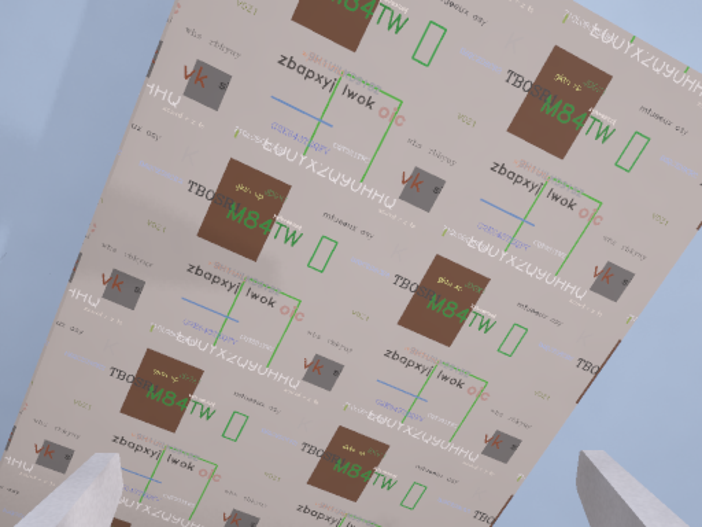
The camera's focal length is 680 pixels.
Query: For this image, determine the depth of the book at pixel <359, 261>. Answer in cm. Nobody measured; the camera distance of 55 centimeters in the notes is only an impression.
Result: Approx. 17.7 centimeters.
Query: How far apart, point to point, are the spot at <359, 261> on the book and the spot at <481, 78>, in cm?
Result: Approx. 5.4 centimeters.
